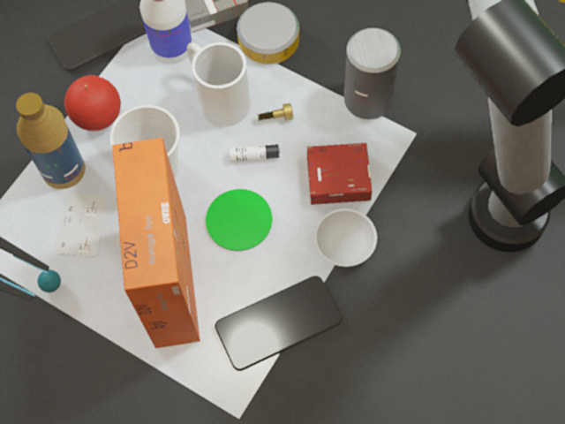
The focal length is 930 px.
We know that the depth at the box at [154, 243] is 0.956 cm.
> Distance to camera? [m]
That 0.956 cm doesn't fit this picture. I'd estimate 0.956 meters.
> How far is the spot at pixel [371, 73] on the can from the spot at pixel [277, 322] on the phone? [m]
Around 0.325 meters
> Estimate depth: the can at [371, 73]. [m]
Around 1.143 meters
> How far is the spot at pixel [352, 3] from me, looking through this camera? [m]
Around 1.329 meters
